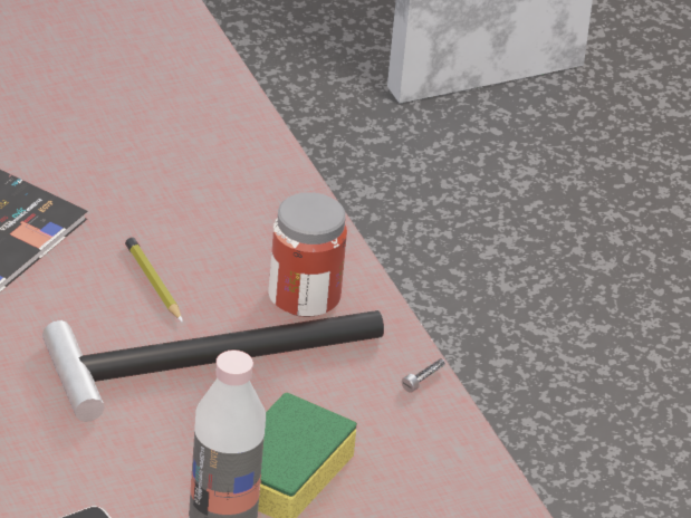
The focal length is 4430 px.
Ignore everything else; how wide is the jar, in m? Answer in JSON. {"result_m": 0.07}
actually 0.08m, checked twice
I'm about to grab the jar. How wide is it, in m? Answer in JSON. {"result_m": 0.08}
